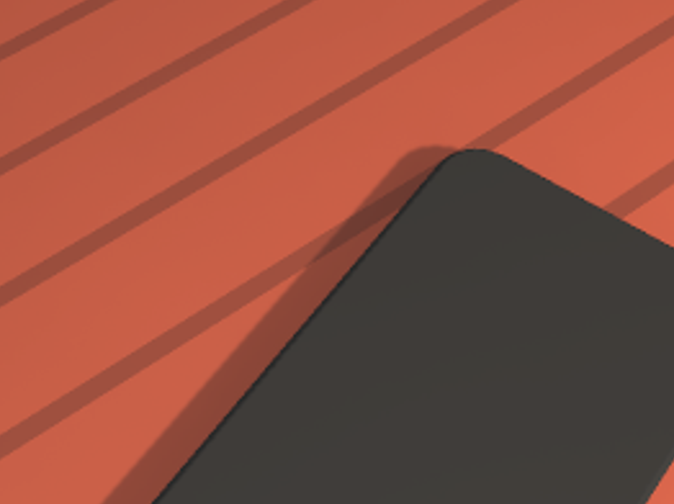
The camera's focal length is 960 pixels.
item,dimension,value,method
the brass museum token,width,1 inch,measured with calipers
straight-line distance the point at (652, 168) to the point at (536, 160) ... 1.1 inches
